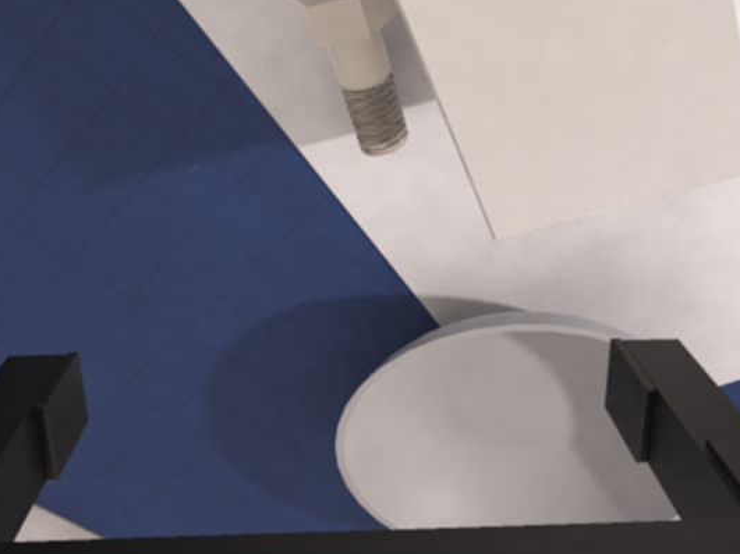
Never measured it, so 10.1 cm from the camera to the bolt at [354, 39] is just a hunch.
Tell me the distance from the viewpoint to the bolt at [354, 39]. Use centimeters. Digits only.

23.6

